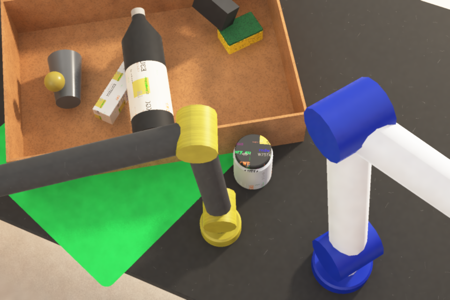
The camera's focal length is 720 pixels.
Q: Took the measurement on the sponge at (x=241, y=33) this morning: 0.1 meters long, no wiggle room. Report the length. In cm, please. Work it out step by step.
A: Physical size ≈ 10.0 cm, as given
There's nothing to calculate: the length is 10.0 cm.
